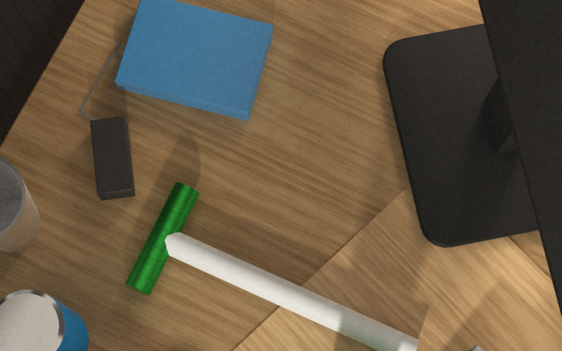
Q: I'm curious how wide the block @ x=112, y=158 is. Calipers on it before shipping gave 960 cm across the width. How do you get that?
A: 960 cm can't be right, so I'll go by the picture.
Distance from the camera ≈ 102.1 cm
Opposite edges: (94, 160), (131, 156)
Size in pixels = √((131 − 94)² + (160 − 156)²) = 37 px
Focal length ≈ 1040 px
Real size = distance from the camera × size in pixels ÷ focal length = 102.1 × 37 ÷ 1040 = 3.6 cm
